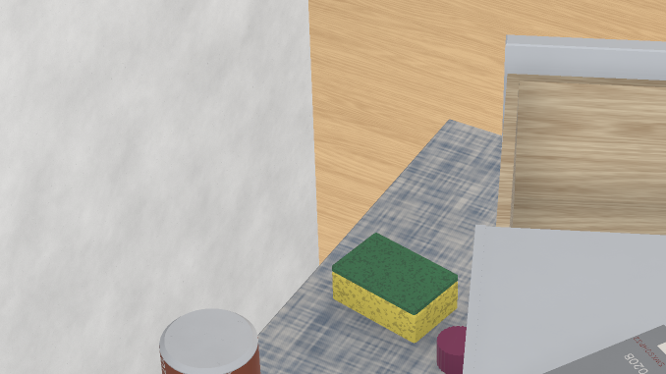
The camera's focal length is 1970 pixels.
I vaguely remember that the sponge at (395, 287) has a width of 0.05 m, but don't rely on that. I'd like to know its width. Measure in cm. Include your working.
Distance from the camera ~ 164.9 cm
Opposite edges: (375, 321), (413, 252)
Size in pixels = sqrt((413 - 375)**2 + (321 - 252)**2) = 79 px
True size = distance from the camera * size in pixels / focal length = 164.9 * 79 / 1970 = 6.6 cm
